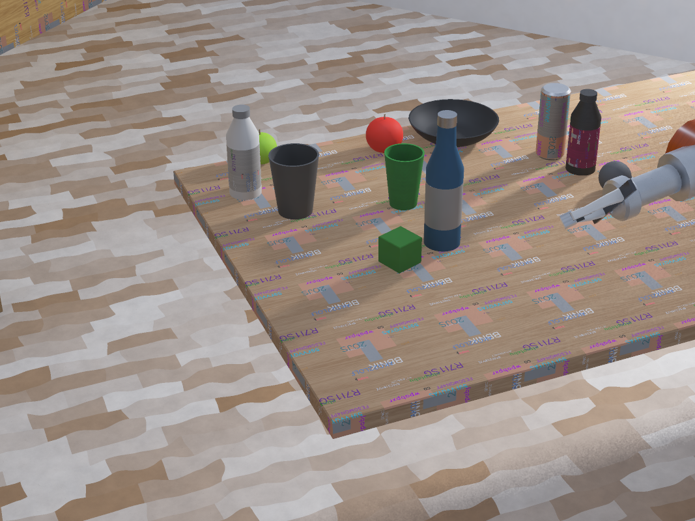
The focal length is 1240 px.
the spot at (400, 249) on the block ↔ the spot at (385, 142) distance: 0.4 metres
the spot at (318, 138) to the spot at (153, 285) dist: 1 metre
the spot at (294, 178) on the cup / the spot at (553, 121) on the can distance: 0.5 metres
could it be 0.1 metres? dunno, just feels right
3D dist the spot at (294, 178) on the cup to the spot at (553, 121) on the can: 0.5 metres
